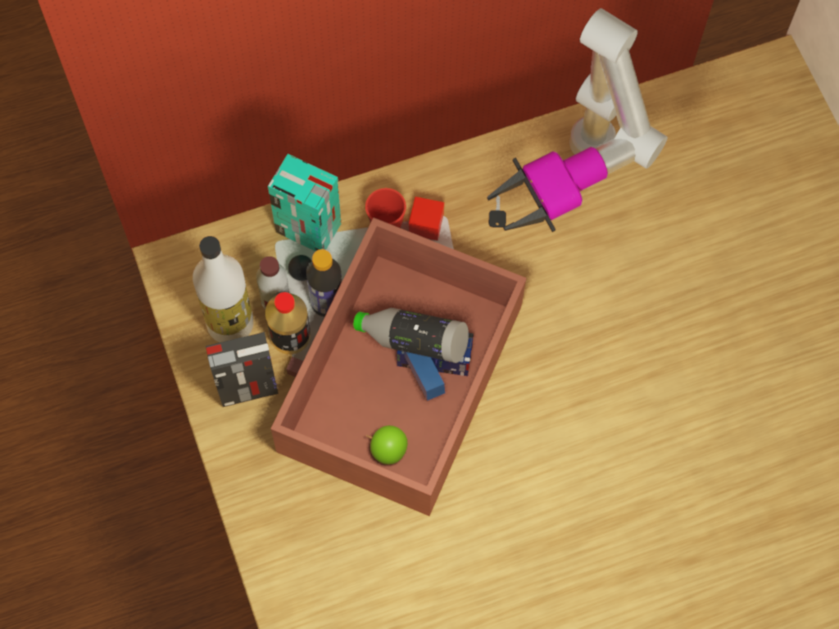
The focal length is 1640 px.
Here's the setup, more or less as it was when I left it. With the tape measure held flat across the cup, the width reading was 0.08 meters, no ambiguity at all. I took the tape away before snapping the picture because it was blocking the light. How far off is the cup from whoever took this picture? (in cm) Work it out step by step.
True size = 8.0 cm, as given
Edge pixels: (365, 203), (405, 210)
Size in pixels = √((405 − 365)² + (210 − 203)²) = 41 px
Distance = focal length × true size / size in pixels = 1640 × 8.0 / 41 = 320.0 cm
